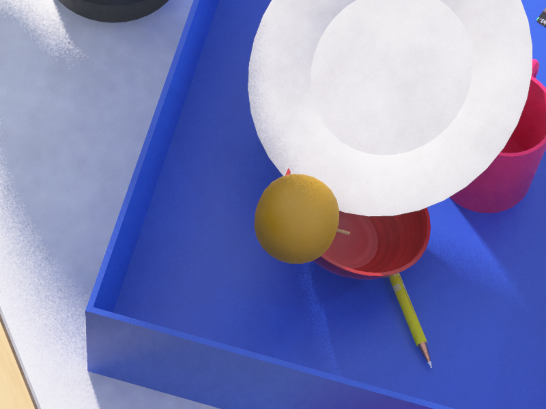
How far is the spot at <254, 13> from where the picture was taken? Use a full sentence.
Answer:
The camera is separated from the spot at <254, 13> by 5.5 ft.
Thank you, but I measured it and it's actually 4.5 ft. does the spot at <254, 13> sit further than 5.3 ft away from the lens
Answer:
No
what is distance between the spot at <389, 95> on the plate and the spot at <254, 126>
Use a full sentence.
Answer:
The direct distance between the spot at <389, 95> on the plate and the spot at <254, 126> works out to 0.4 ft.
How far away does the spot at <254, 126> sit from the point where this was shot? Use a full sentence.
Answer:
The distance between the lens and the spot at <254, 126> is 4.4 ft.
